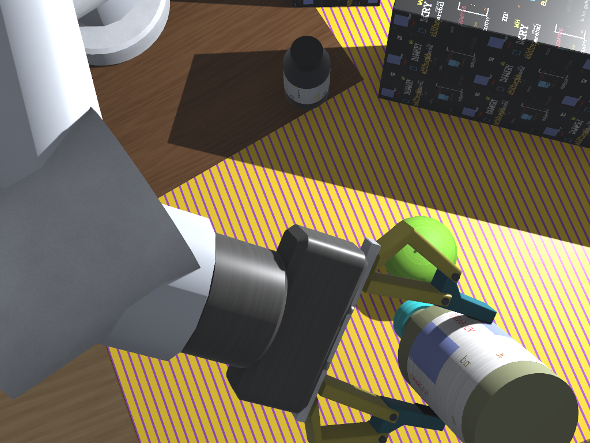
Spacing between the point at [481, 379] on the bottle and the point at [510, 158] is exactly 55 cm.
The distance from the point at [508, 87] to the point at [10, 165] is 61.3 cm.
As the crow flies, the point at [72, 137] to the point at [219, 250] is 9.8 cm.
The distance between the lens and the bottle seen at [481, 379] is 61.5 cm.
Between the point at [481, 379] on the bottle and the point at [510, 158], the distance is 55 cm.
